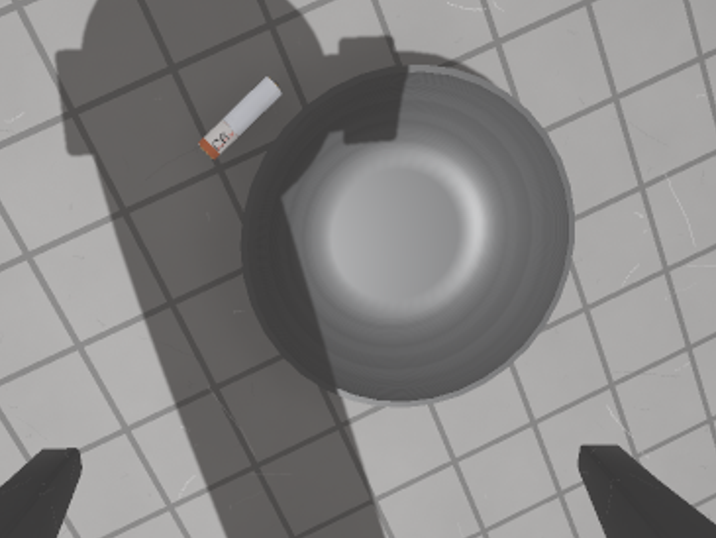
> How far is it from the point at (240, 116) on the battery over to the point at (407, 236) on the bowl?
10 centimetres
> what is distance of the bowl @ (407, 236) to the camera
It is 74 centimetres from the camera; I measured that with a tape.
74 centimetres
